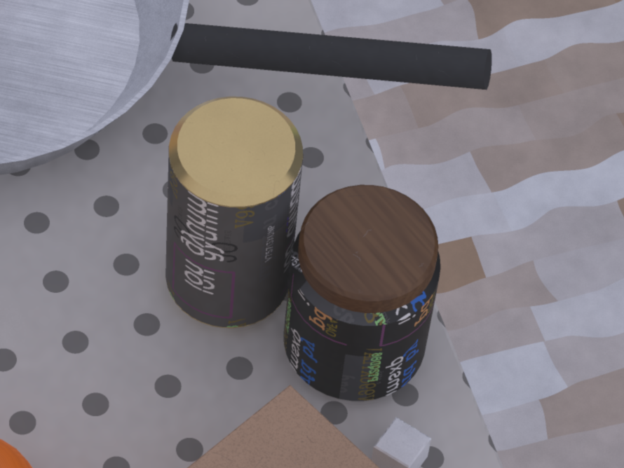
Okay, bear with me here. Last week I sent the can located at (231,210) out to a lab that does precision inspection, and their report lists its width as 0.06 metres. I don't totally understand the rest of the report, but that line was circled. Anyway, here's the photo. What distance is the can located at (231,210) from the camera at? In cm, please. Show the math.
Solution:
Physical size ≈ 6.0 cm (as stated)
Edge pixels: (167, 210), (296, 213)
Apparent size = √((296 − 167)² + (213 − 210)²) = 129 px
Focal length ≈ 2590 px
Distance = focal length × physical size ÷ apparent size = 2590 × 6.0 ÷ 129 = 120.5 cm
